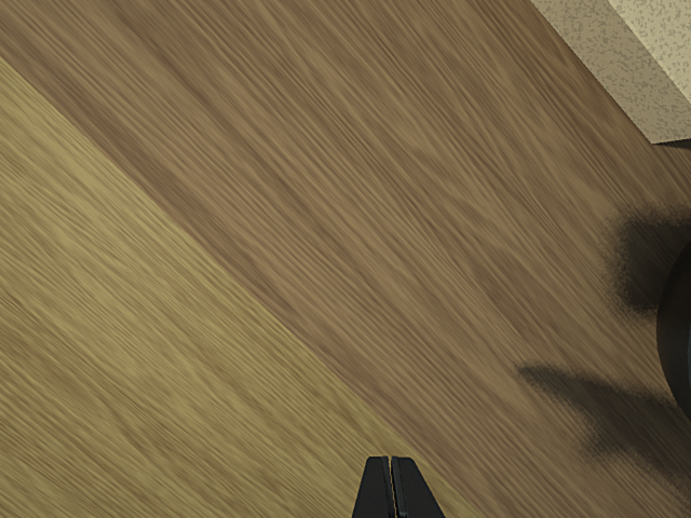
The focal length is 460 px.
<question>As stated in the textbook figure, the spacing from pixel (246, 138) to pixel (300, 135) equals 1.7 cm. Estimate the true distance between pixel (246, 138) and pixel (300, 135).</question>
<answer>Straight line: 1.7 cm.</answer>
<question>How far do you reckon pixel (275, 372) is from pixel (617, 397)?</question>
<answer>I get 70.6 cm.</answer>
